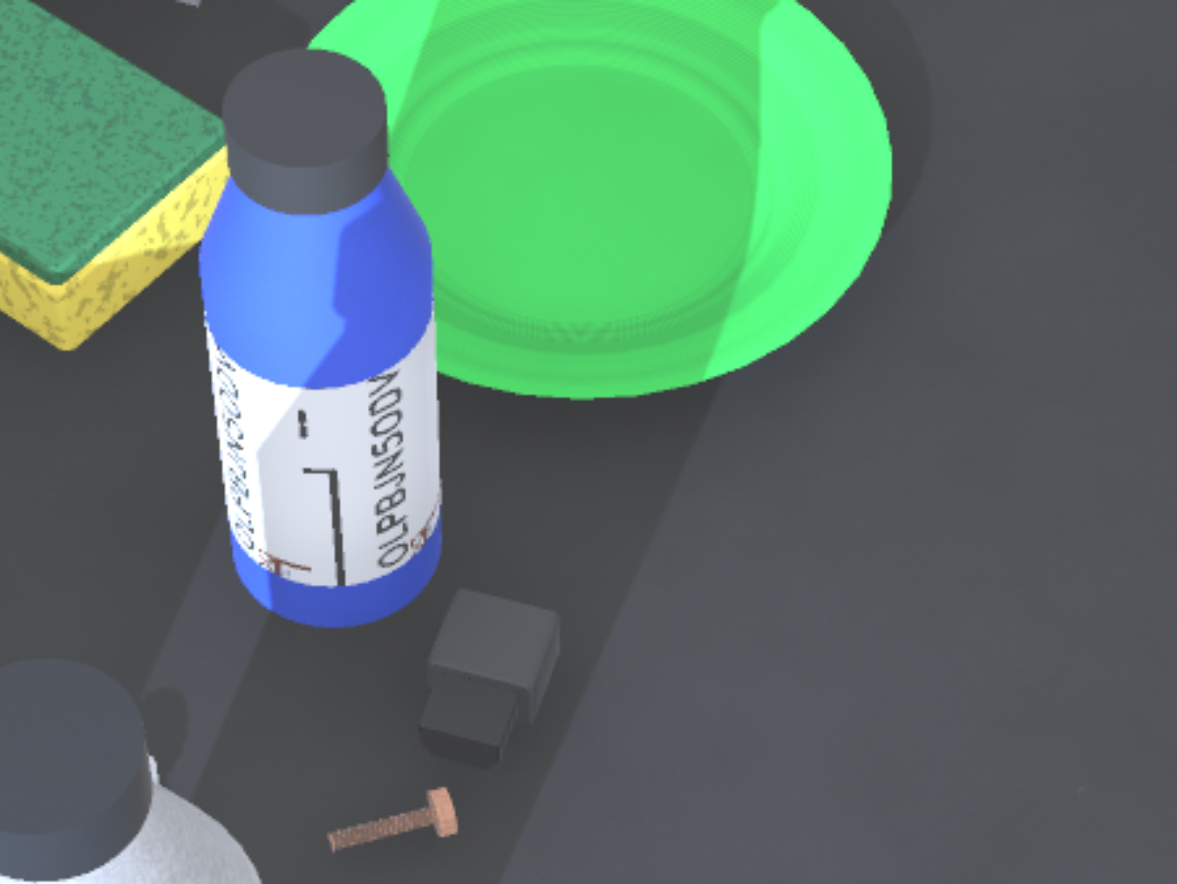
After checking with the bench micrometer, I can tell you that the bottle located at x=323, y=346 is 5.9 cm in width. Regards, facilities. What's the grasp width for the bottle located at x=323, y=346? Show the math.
Real size ≈ 5.9 cm (your figure)
There's nothing to calculate: the width is 5.9 cm.
